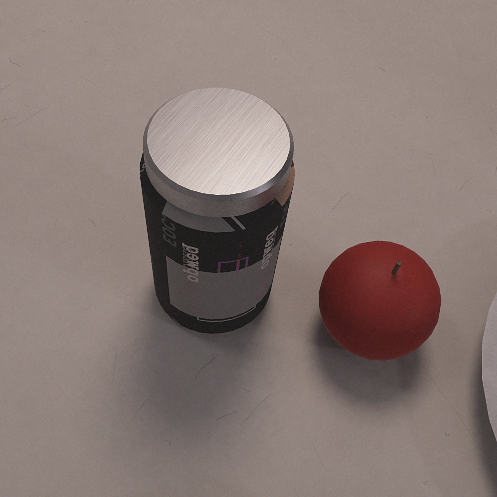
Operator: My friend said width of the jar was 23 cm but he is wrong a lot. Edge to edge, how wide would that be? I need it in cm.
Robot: 6.6
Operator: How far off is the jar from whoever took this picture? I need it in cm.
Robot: 24.1
